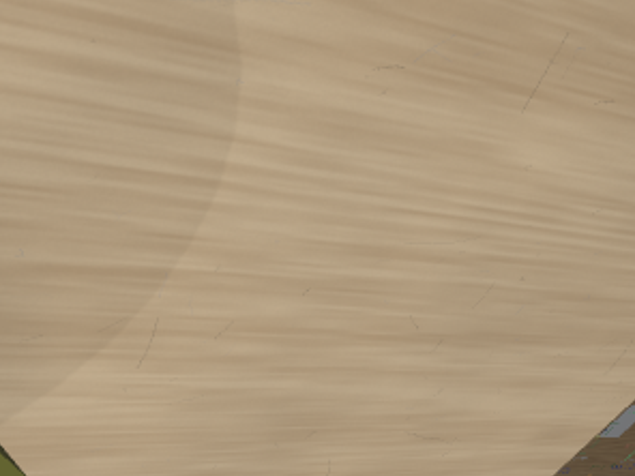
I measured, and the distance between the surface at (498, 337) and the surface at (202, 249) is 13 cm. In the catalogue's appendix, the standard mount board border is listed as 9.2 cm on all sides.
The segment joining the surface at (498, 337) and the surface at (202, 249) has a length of 13 cm.
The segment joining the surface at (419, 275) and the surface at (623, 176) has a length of 6 cm.
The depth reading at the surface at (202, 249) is 27 cm.
